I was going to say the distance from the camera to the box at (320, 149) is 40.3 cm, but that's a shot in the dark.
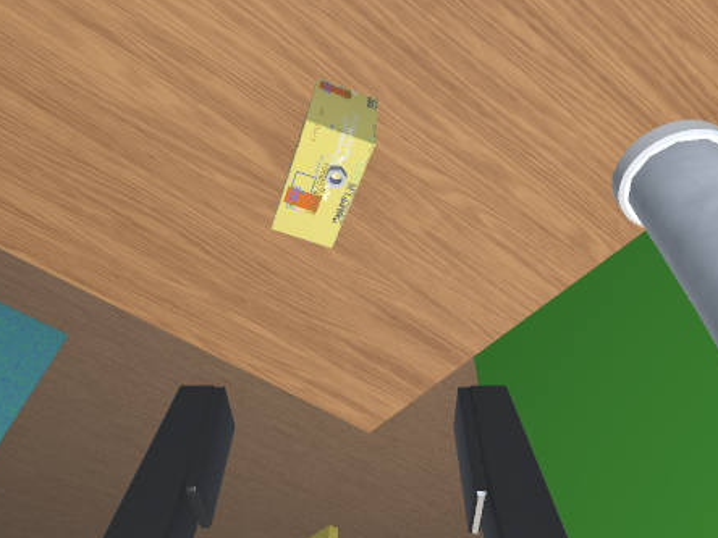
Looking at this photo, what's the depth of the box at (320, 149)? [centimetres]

36 cm

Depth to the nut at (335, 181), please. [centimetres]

37.1 cm

